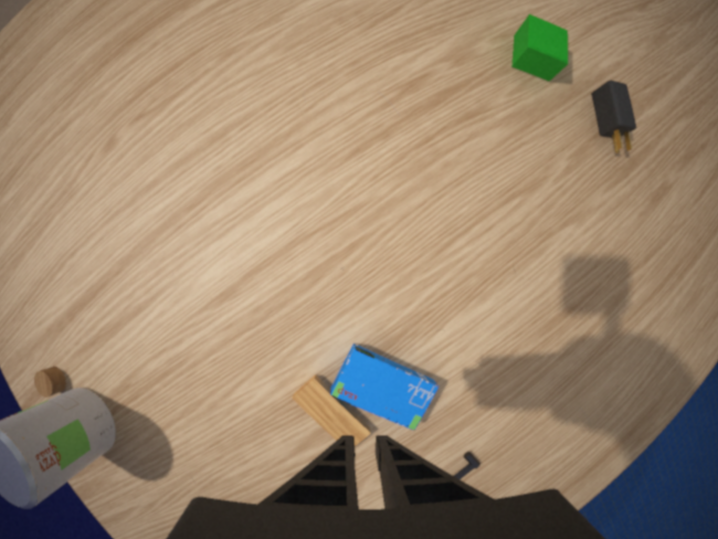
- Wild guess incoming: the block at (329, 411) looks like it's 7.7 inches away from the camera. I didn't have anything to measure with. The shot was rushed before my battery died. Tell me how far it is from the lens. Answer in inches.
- 10.6 inches
